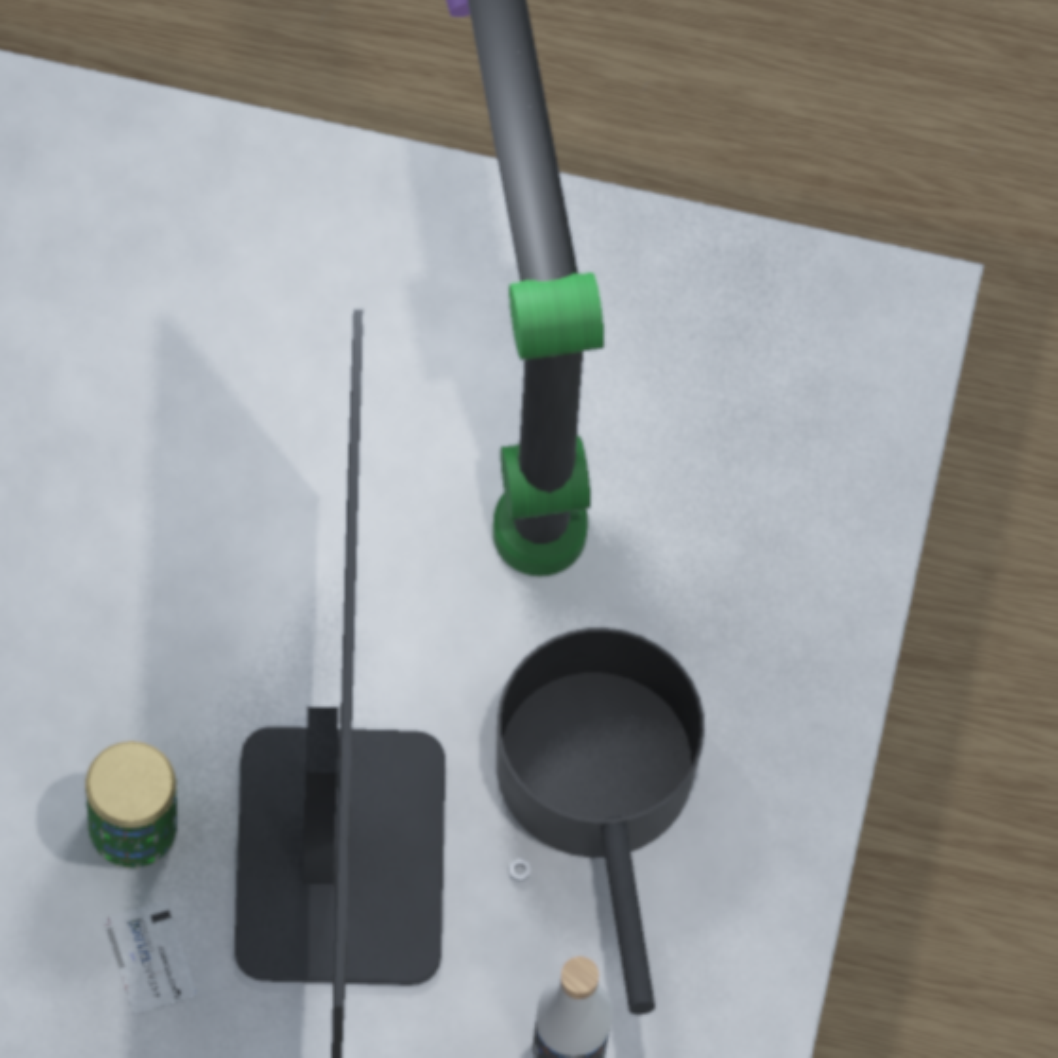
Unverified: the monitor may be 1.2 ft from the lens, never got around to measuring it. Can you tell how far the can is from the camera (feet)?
17.4 ft.

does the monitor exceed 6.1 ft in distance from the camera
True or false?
True.

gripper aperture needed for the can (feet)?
0.2 ft.

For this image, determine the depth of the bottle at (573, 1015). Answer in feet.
17 ft.

